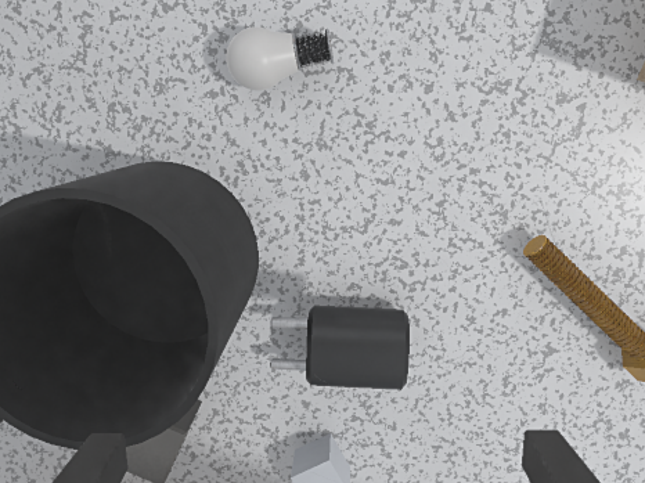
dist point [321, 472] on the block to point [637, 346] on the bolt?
14.3 centimetres.
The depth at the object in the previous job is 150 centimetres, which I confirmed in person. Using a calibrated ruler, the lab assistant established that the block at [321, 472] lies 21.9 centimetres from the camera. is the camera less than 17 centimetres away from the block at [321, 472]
No.
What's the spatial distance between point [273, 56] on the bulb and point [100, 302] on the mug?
12.3 centimetres.
